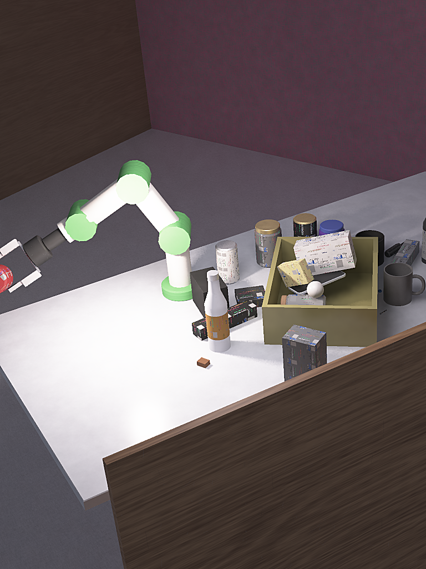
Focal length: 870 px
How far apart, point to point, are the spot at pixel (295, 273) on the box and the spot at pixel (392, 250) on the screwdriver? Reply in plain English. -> Taking depth into account, the spot at pixel (295, 273) on the box and the spot at pixel (392, 250) on the screwdriver are 0.43 metres apart.
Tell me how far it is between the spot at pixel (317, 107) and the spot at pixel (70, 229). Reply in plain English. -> Between the spot at pixel (317, 107) and the spot at pixel (70, 229), the distance is 3.3 metres.
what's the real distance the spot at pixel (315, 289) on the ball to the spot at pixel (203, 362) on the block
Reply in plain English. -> The distance from the spot at pixel (315, 289) on the ball to the spot at pixel (203, 362) on the block is 0.37 metres.
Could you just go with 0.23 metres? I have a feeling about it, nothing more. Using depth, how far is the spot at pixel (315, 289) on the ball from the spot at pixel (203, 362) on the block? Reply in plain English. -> From the spot at pixel (315, 289) on the ball to the spot at pixel (203, 362) on the block it is 0.37 metres.
